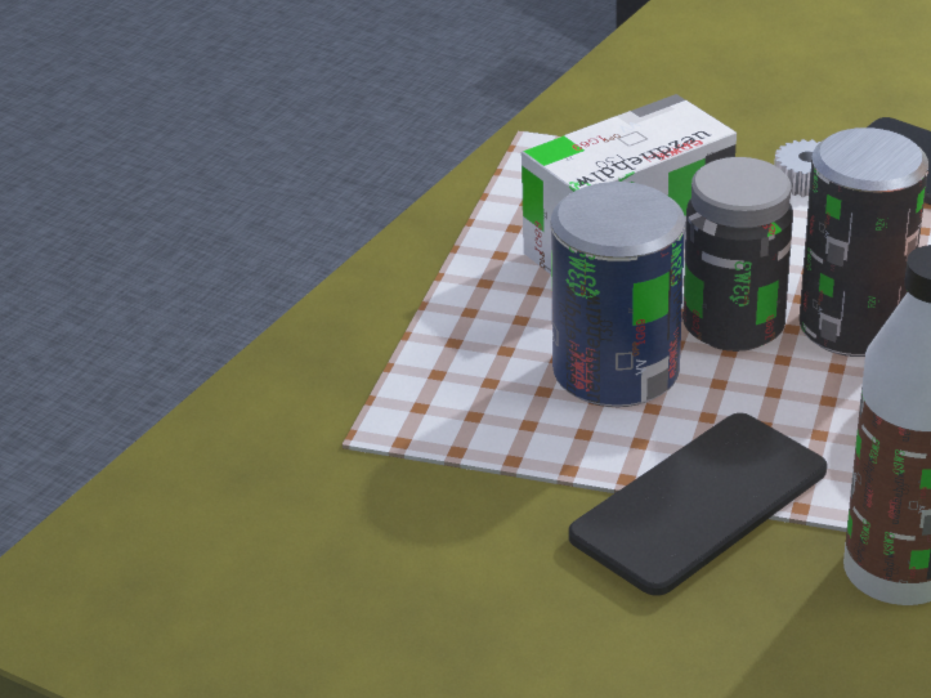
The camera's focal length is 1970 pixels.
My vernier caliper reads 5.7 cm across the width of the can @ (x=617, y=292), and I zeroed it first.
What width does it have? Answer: 5.7 cm
